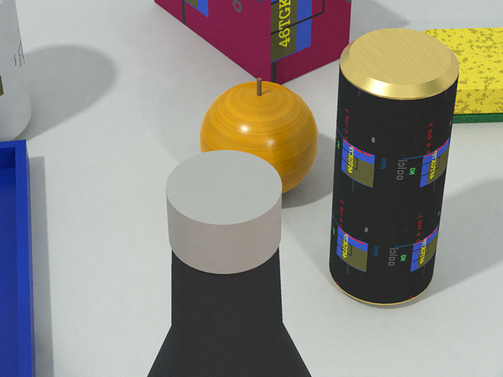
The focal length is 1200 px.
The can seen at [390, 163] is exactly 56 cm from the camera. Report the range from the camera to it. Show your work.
Distance from the camera ≈ 56.0 cm (given)
So the depth is 56.0 cm.
